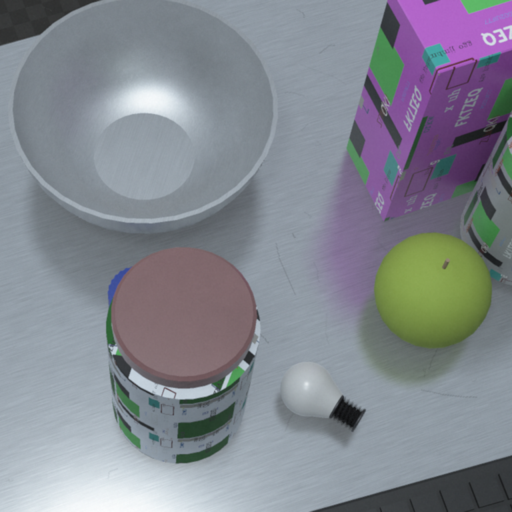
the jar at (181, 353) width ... 0.078m.
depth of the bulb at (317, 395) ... 0.735m.
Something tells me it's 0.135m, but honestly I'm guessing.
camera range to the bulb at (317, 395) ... 0.735m.
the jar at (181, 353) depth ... 0.622m.
